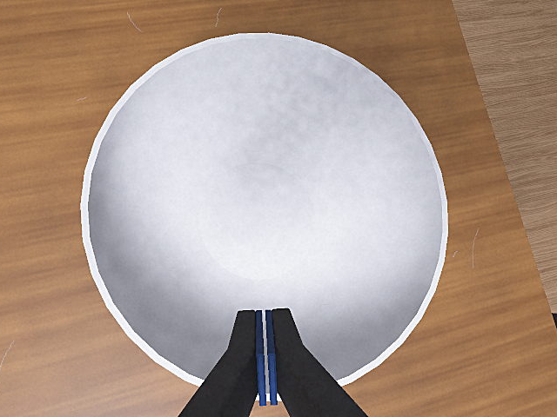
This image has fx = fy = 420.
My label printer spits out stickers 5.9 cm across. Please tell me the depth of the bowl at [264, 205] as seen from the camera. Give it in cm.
25.1 cm
